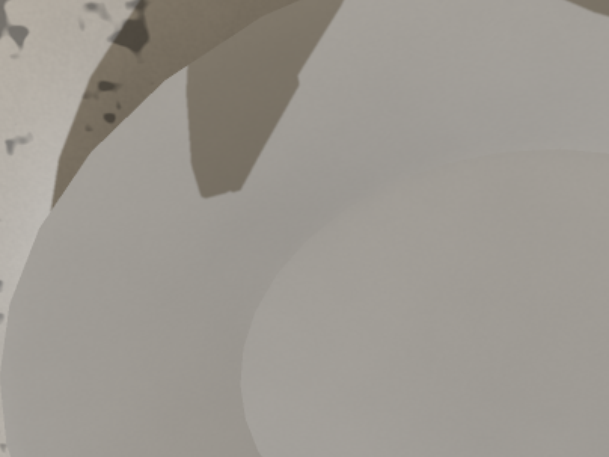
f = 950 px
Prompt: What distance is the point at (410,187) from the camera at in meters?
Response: The point at (410,187) sits about 0.151 metres away.

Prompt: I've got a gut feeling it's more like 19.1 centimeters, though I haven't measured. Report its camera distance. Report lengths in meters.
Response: Its depth is about 0.151 metres.

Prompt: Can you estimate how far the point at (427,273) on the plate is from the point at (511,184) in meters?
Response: The distance is about 0.021 metres.

